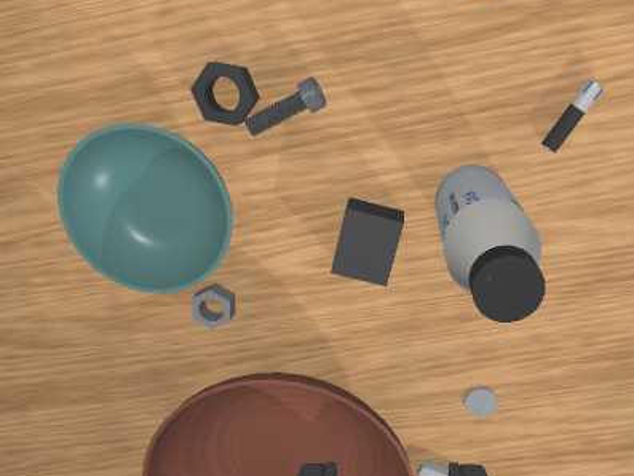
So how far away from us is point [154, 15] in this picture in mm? approximately 368 mm
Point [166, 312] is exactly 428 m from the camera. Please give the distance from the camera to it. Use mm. Roughly 428 mm. The 428 m figure must have the wrong number or unit.
